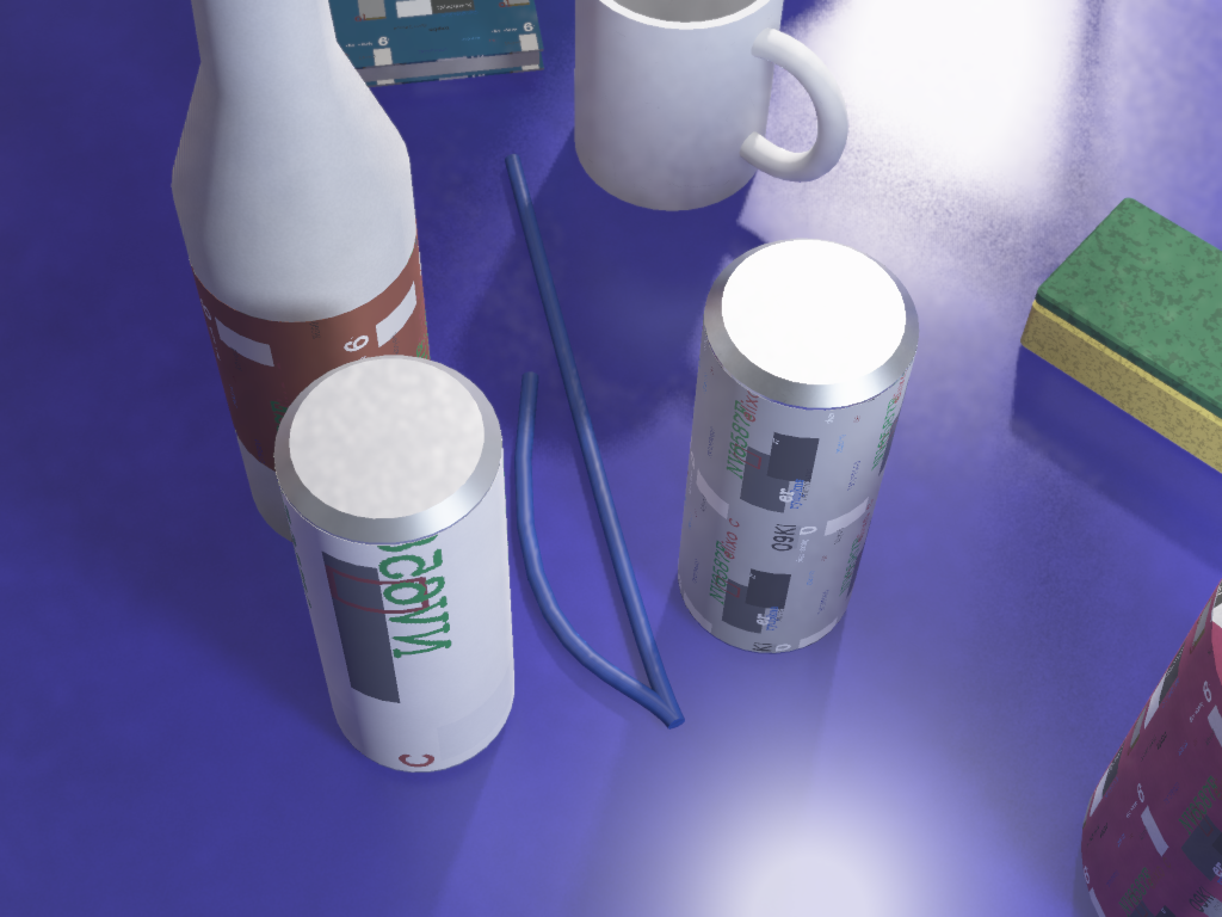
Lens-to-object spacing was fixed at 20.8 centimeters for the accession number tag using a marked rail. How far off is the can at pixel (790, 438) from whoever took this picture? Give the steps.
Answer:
True size: about 5.1 cm
Opposite edges: (692, 421), (883, 469)
Size in pixels = sqrt((883 - 692)^2 + (469 - 421)^2) = 197 px
Focal length: about 1810 px
Depth = focal length * true size / size in pixels = 1810 * 5.1 / 197 = 46.9 cm
